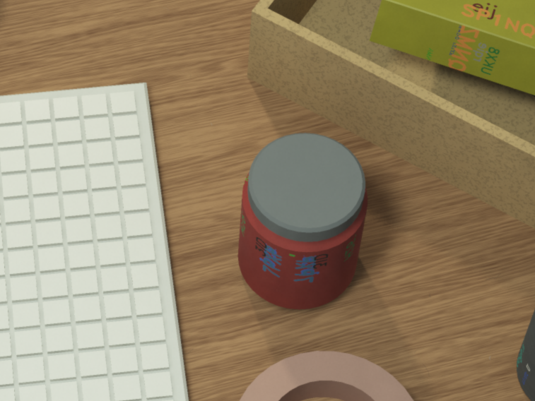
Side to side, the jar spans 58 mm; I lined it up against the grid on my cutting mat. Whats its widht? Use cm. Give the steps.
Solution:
Real span = 5.8 cm (your figure)
Answer: 5.8 cm
